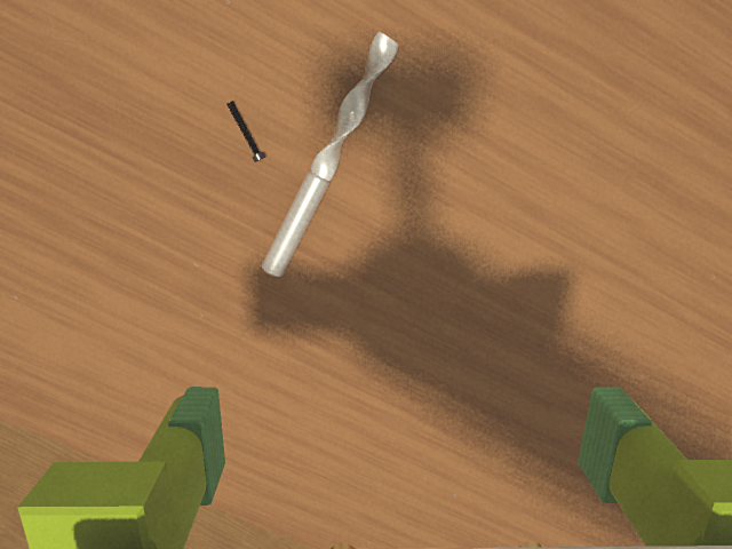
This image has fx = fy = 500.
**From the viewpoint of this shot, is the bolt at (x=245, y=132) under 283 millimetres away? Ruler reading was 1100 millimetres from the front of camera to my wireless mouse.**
Yes

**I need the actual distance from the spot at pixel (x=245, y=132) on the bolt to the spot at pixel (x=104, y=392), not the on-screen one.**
~172 millimetres

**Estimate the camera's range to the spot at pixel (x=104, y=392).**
~286 millimetres

